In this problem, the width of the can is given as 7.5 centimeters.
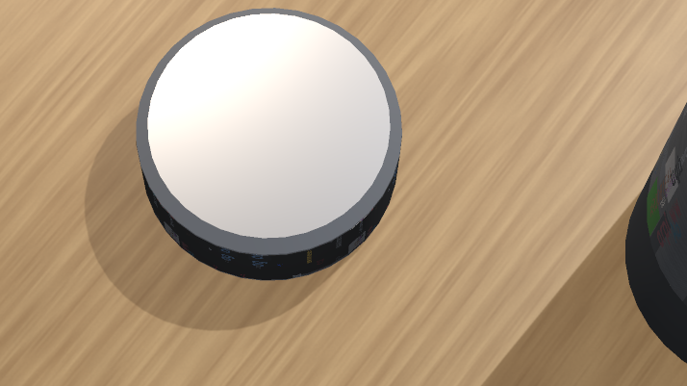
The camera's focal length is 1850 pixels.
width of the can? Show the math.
Physical size ≈ 7.5 cm (given)
So the width is 7.5 cm.
